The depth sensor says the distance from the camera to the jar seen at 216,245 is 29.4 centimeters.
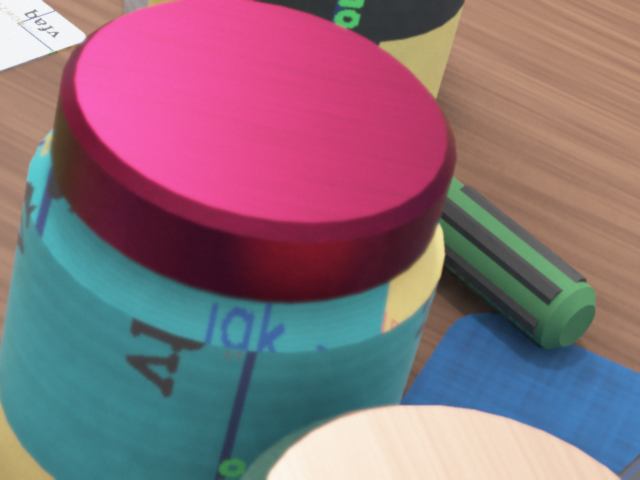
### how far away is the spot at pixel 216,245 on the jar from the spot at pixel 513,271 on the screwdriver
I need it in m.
0.214

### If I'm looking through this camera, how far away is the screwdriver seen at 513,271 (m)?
0.5

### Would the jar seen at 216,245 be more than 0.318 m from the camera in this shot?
nope

